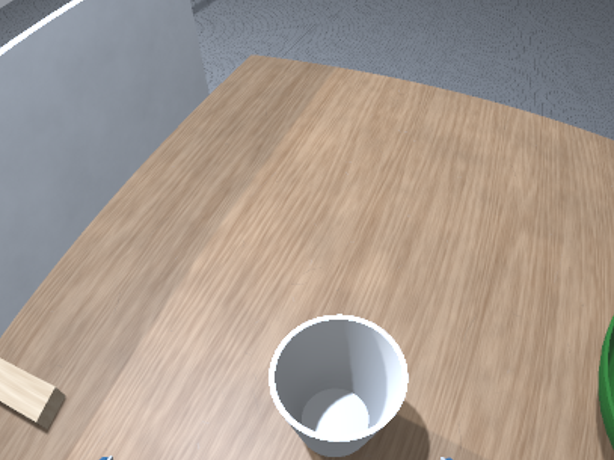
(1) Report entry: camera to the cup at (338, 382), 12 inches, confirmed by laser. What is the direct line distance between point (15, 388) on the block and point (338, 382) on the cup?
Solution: 9.8 inches
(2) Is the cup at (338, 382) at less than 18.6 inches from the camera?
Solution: yep
